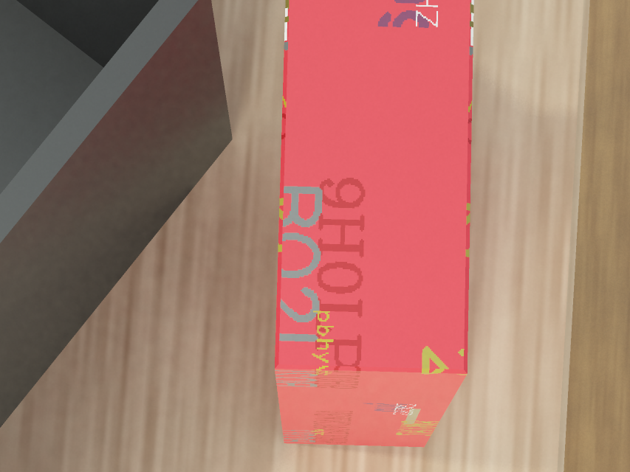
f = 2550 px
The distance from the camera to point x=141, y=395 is 71 cm.
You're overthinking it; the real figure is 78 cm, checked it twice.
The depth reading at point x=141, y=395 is 78 cm.
